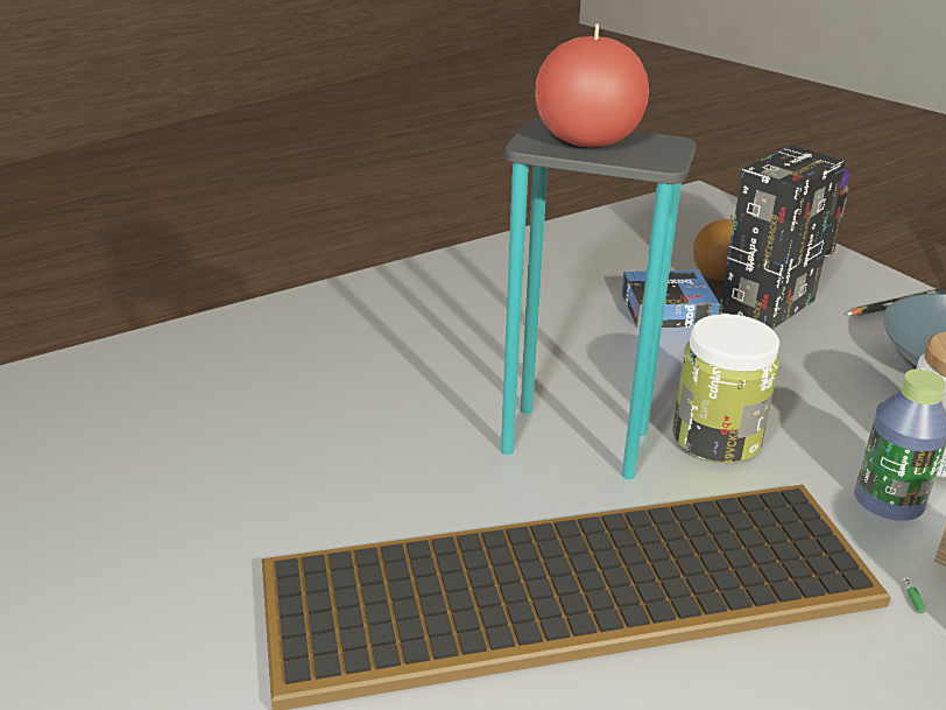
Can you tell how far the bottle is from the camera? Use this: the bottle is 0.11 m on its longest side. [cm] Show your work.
Actual size = 11.0 cm (as stated)
Edges: (885, 518), (927, 371)
Apparent size = √((927 − 885)² + (518 − 371)²) = 153 px
Focal length ≈ 1010 px
Depth = focal length × actual size ÷ apparent size = 1010 × 11.0 ÷ 153 = 72.6 cm
